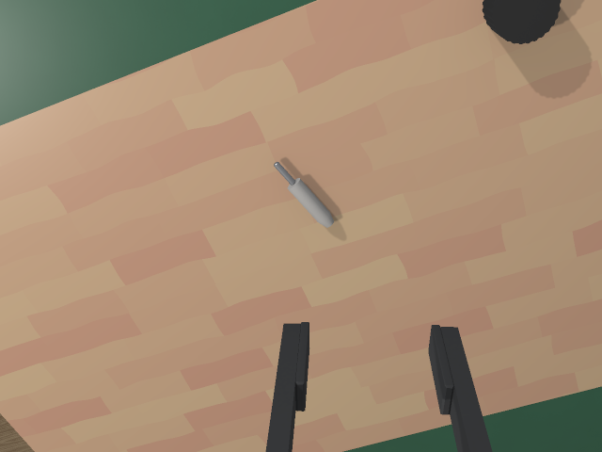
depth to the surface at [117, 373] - 18 in
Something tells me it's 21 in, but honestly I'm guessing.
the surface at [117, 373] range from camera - 18 in
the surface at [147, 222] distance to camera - 16 in
